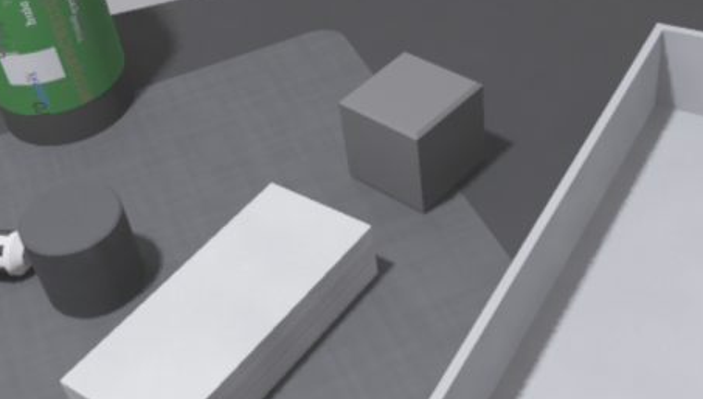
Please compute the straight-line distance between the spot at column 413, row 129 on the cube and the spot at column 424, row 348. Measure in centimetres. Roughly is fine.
roughly 7 cm
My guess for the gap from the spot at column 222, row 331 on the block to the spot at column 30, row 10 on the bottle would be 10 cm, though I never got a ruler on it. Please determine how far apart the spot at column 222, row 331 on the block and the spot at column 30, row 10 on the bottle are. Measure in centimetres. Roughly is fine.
Around 14 cm, point to point.
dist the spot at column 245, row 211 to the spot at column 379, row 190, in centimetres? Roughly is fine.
roughly 5 cm
